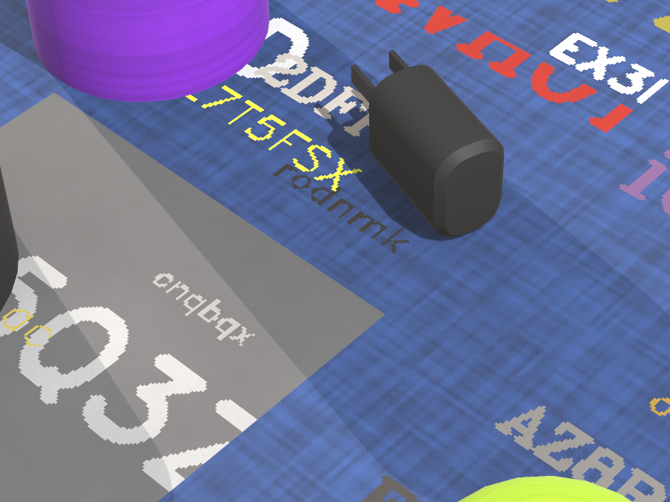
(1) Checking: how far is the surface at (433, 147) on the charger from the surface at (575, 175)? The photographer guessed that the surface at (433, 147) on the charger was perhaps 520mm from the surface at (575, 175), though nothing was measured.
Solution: 56mm
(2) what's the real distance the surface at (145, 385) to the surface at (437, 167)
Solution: 98mm
